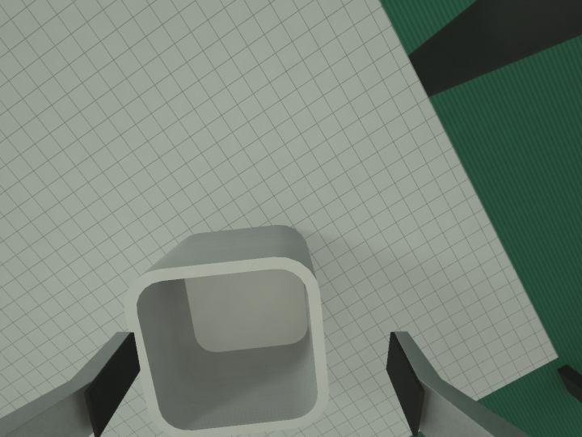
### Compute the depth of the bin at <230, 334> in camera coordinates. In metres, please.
0.284 metres

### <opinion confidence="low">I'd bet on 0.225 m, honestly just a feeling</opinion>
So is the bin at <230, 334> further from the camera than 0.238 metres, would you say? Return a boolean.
True

